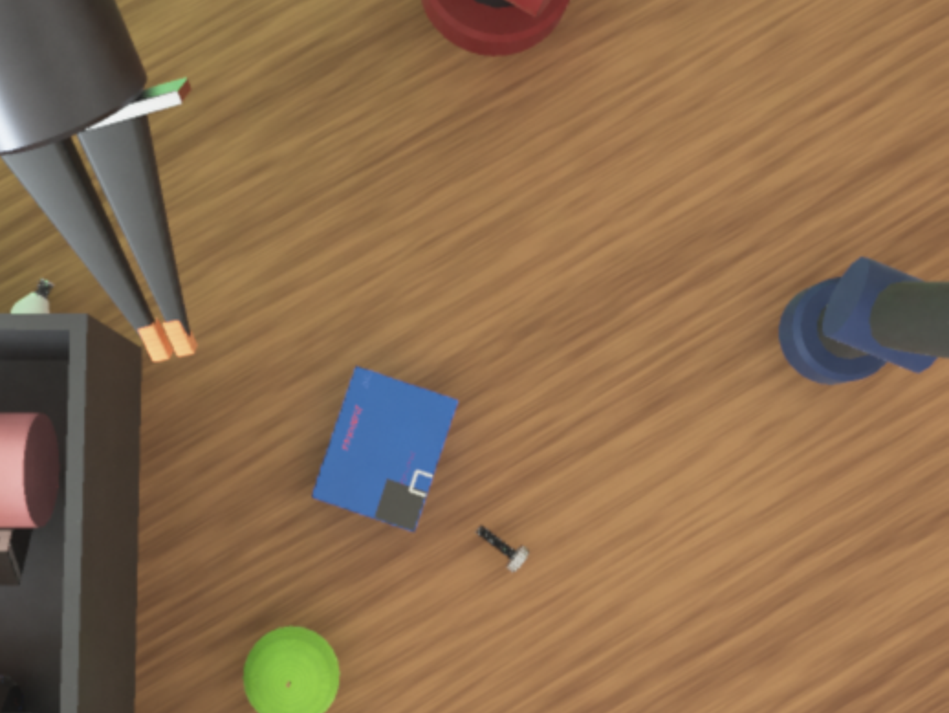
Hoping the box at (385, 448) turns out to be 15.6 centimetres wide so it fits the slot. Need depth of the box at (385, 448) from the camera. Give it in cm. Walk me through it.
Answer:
Real size ≈ 7.1 cm
Opposite edges: (334, 432), (435, 466)
Size in pixels = √((435 − 334)² + (466 − 432)²) = 107 px
Focal length ≈ 1190 px
Depth = focal length × real size ÷ size in pixels = 1190 × 7.1 ÷ 107 = 79.0 cm
